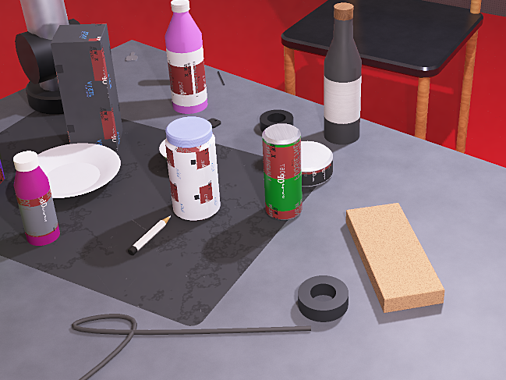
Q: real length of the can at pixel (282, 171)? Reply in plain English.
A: The overall length of the can at pixel (282, 171) works out to 14 centimetres.
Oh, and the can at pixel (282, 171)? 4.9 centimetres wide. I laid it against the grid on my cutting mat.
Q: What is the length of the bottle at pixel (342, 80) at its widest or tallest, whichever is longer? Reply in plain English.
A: The true length of the bottle at pixel (342, 80), not its pixel size, is 22.5 centimetres.
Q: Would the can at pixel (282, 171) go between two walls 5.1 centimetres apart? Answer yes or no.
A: Yes
